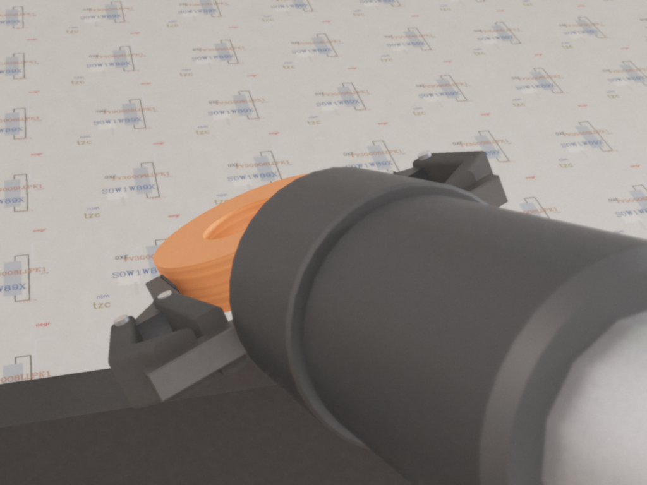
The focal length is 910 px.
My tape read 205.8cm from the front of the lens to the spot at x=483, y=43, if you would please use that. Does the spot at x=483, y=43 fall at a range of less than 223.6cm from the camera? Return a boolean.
True
